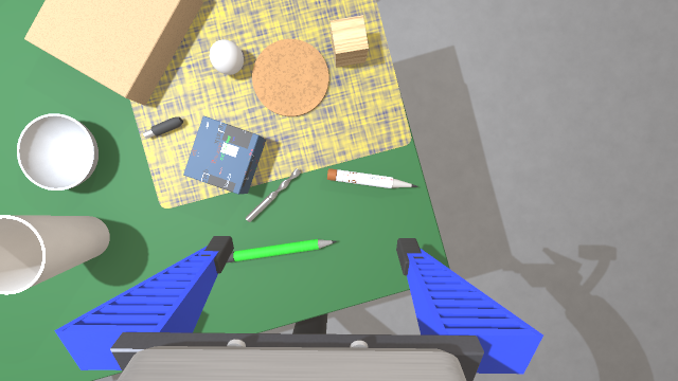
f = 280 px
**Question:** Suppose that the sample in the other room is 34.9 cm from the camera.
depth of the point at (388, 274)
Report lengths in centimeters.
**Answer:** 38.4 cm.

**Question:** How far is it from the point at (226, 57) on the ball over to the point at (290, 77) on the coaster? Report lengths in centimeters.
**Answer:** 7.9 cm.

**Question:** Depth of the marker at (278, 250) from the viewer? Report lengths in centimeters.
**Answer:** 36.9 cm.

